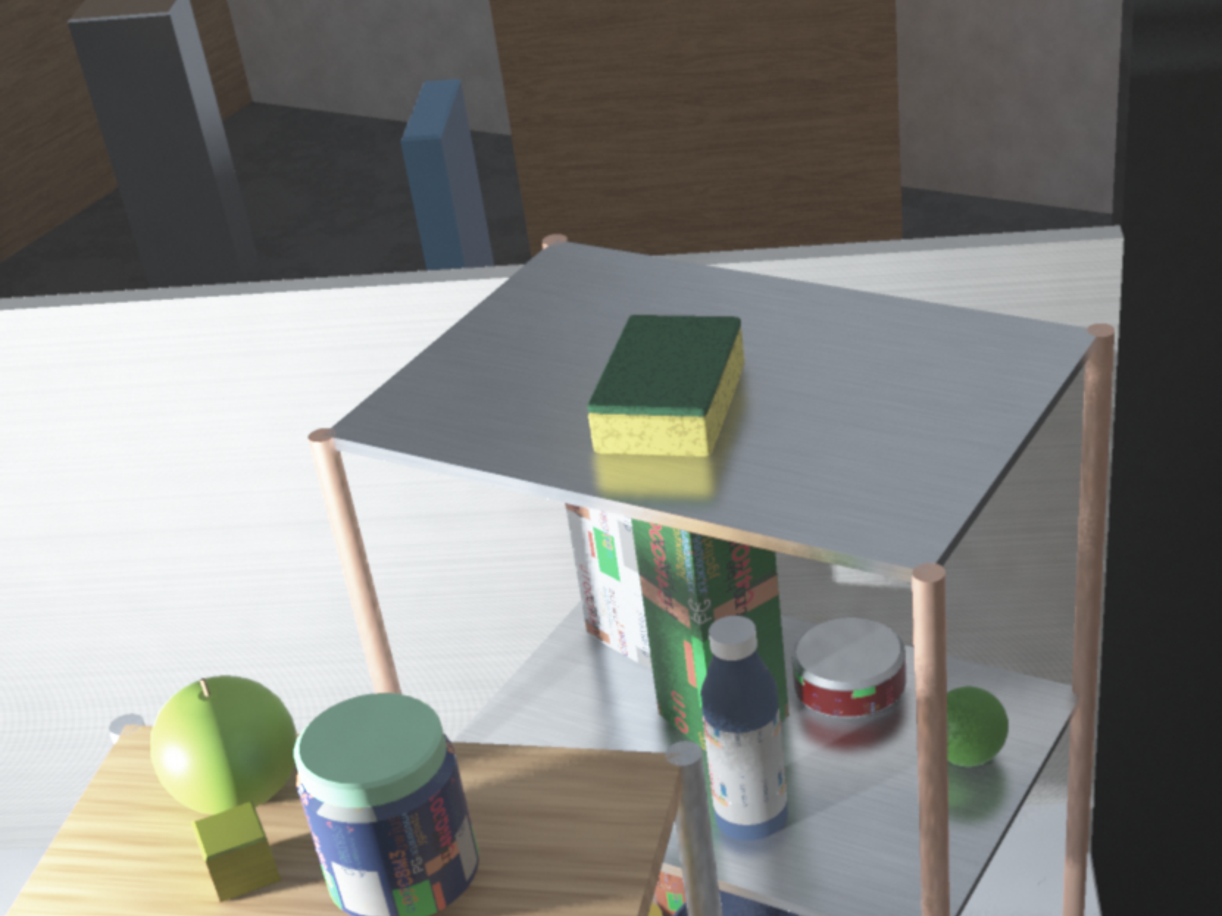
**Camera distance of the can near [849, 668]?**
138.7cm

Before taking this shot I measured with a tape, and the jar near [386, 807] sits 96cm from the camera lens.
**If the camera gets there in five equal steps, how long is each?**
19.2cm

